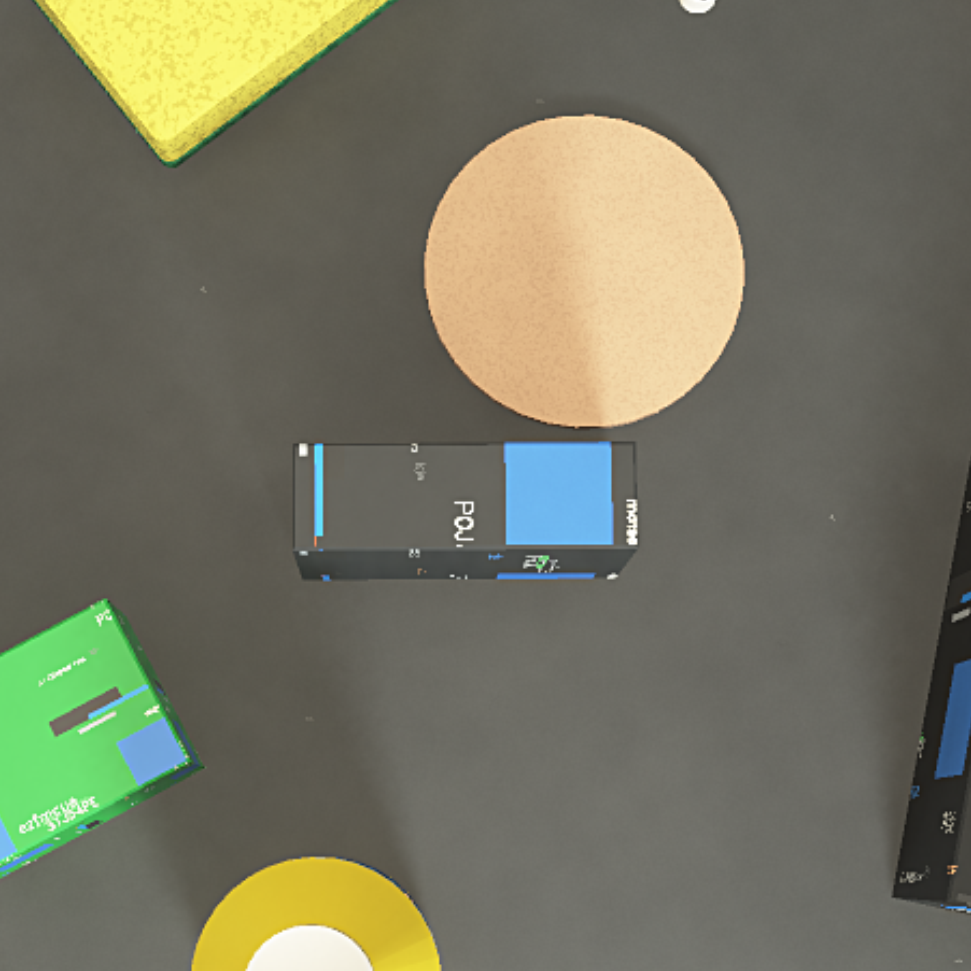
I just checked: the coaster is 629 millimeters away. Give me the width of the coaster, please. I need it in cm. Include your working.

Depth ≈ 62.9 cm (as stated)
Endpoints: (425, 272), (741, 272)
Apparent size = 741 − 425 = 316 px
Focal length ≈ 2520 px
Actual size = depth × apparent size ÷ focal length = 62.9 × 316 ÷ 2520 = 7.9 cm
